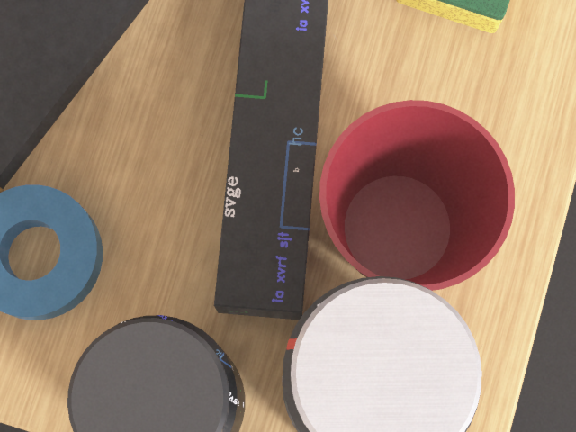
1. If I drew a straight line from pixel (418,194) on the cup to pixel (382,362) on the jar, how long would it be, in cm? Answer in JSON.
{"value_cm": 18}
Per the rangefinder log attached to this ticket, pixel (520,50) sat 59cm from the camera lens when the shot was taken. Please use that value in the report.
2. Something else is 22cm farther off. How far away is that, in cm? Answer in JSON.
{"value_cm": 81}
